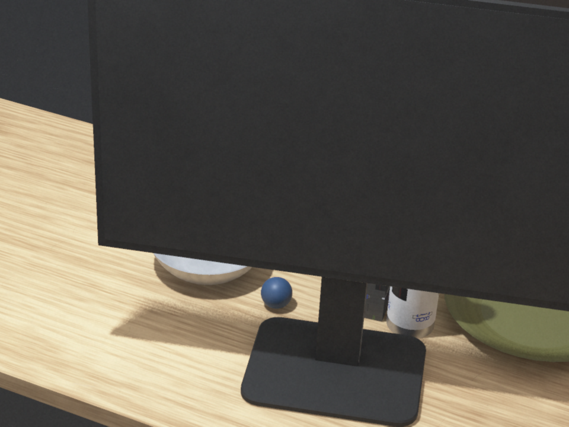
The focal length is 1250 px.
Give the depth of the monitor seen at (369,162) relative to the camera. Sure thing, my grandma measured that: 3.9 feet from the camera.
That's given as 3.9 feet.

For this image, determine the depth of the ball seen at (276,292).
The depth is 4.6 feet.

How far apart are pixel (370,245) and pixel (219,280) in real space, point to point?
Straight line: 0.8 feet.

